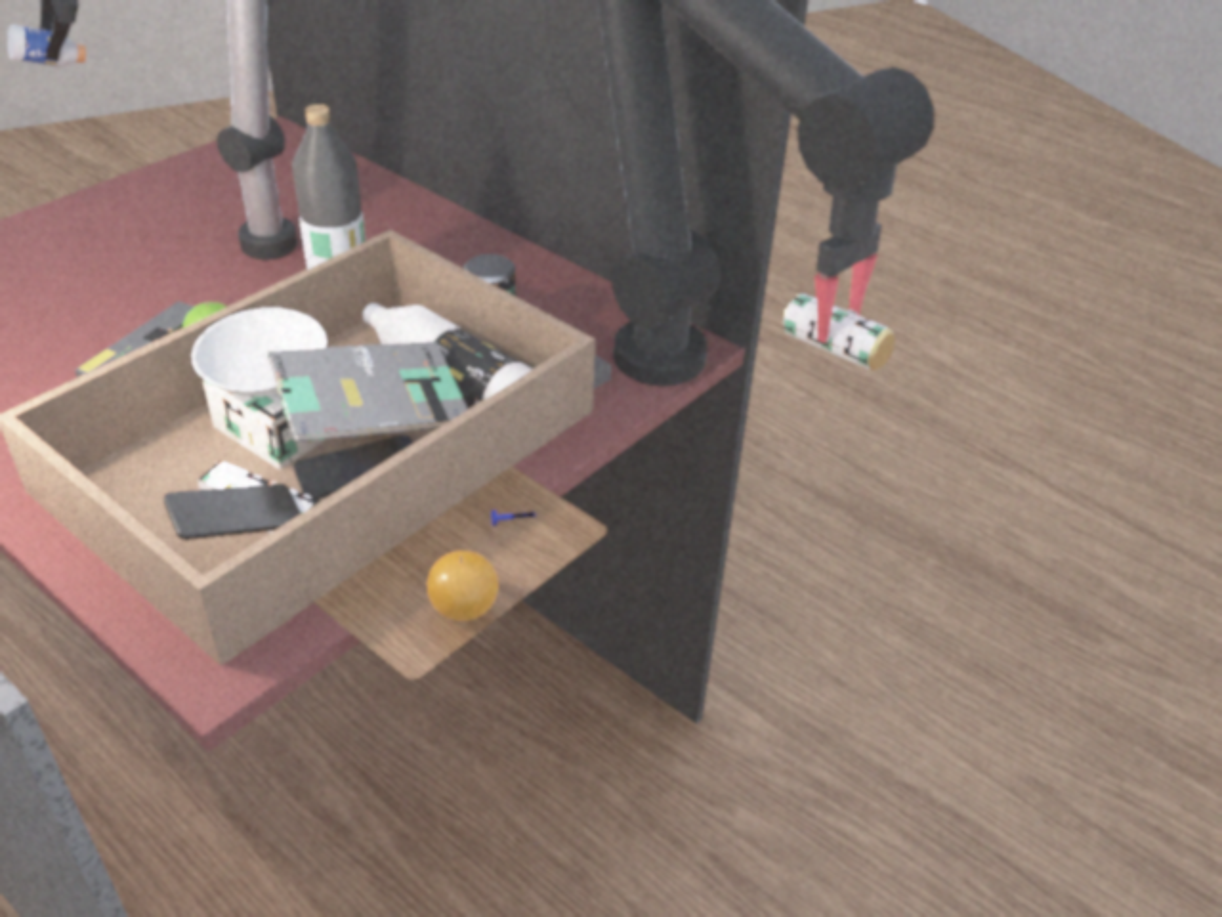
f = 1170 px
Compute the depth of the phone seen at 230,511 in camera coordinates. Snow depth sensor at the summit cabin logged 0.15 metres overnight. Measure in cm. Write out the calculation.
Physical span ≈ 14.2 cm
Edge pixels: (170, 516), (297, 506)
Apparent span = √((297 - 170)² + (516 - 506)²) = 127 px
Distance = focal length · physical span / apparent span = 1170 · 14.2 / 127 = 130.8 cm
